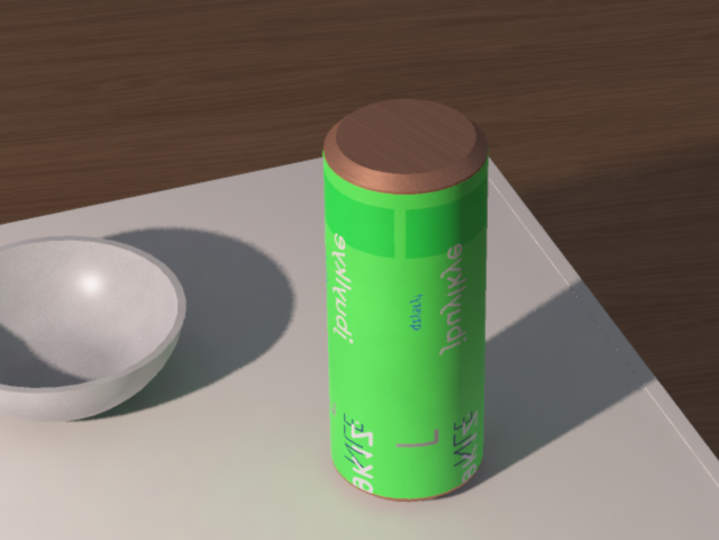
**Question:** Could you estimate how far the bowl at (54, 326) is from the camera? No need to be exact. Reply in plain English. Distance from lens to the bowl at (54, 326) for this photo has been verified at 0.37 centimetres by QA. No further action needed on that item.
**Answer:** It looks closer to 96 centimetres, so I'd double-check that 0.37 centimetres.

